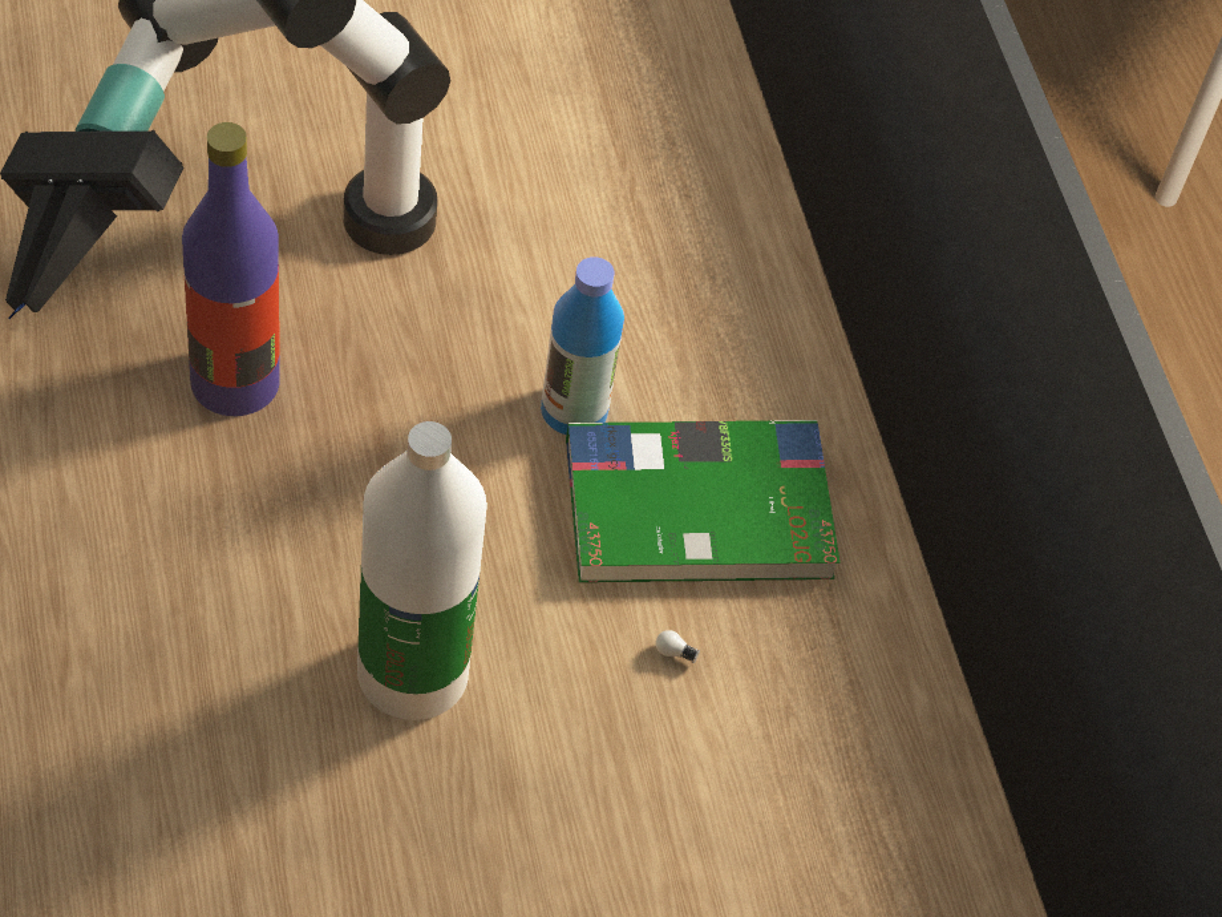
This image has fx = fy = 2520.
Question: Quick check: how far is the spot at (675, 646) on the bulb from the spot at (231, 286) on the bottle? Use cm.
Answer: approx 45 centimeters

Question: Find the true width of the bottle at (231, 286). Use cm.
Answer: Just about 7 centimeters.

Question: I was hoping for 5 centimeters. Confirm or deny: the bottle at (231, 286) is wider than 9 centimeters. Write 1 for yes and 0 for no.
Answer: 0

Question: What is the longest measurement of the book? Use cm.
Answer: 21 centimeters or so.

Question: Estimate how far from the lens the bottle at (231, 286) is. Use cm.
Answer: I'd estimate 198 centimeters.

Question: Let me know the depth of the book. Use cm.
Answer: Estimated at 206 centimeters.

